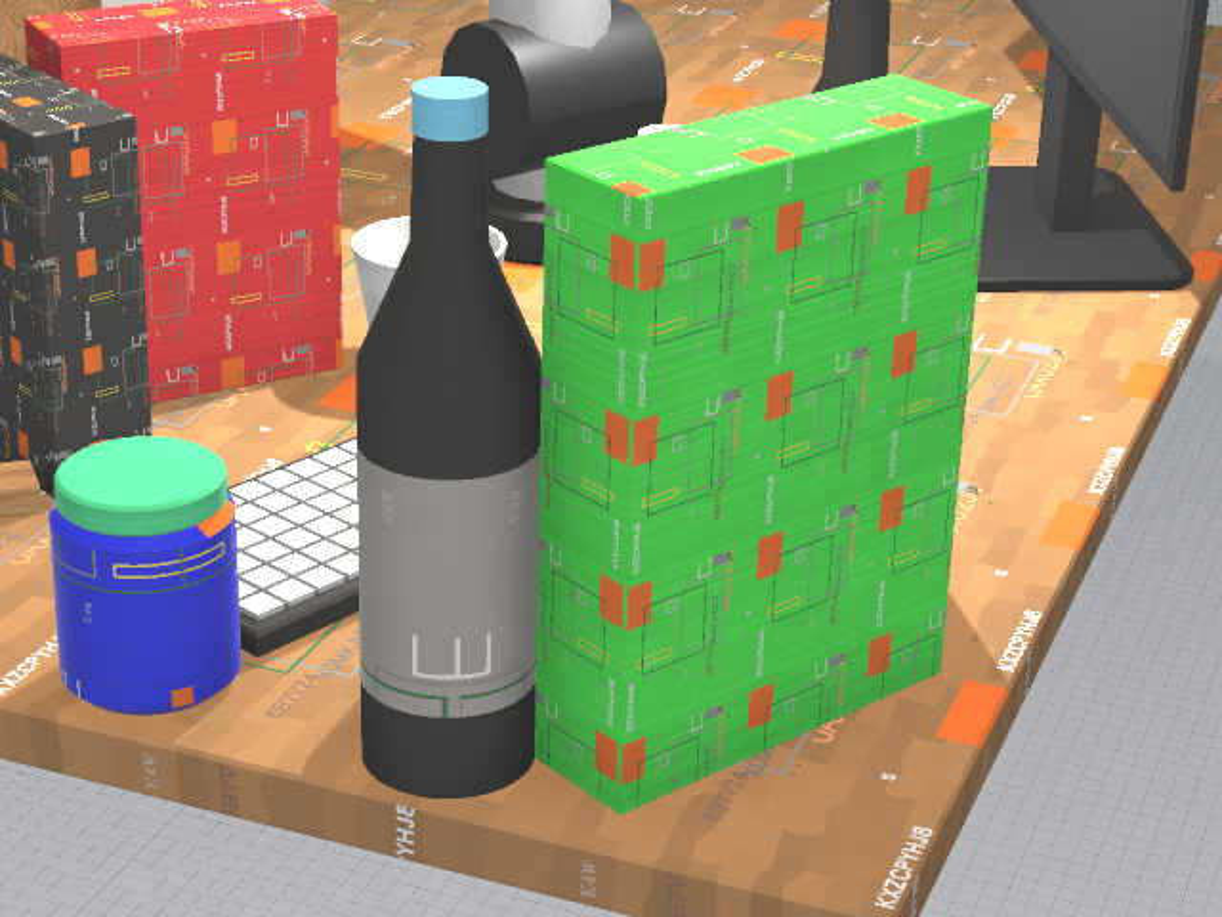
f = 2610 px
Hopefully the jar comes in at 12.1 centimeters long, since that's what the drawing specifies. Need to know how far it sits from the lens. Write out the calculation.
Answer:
Physical span ≈ 12.4 cm
Endpoints: (139, 436), (150, 713)
Span in pixels = √((150 - 139)² + (713 - 436)²) = 277 px
Depth = focal length × physical span / span in pixels = 2610 × 12.4 / 277 = 116.8 cm
